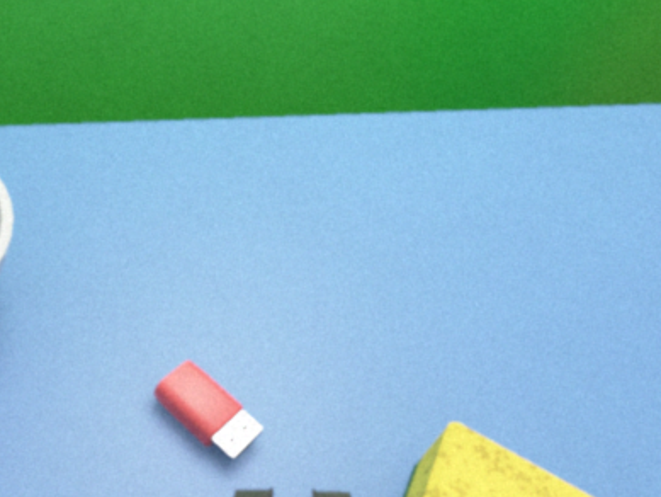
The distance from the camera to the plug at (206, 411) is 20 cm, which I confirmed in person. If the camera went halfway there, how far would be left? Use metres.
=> 0.1 meters.
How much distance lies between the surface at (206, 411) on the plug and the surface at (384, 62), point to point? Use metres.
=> 0.599 meters.
